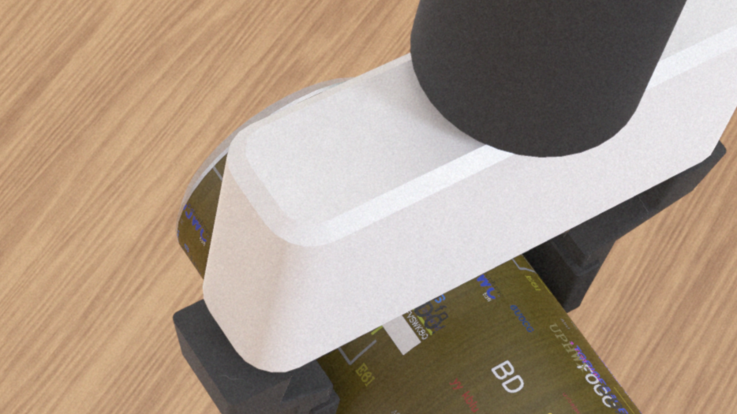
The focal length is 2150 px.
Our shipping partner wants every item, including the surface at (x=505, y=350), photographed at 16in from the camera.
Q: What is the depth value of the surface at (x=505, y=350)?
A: 18.7in
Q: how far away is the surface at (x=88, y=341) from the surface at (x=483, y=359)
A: 42.2in
